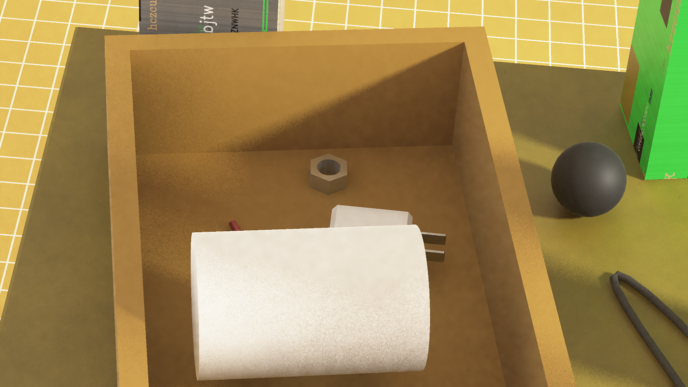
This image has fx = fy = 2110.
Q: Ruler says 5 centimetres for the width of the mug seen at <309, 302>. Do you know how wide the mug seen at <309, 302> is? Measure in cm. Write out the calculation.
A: Real span: about 5.0 cm (given)
There's nothing to calculate: the width is 5.0 cm.
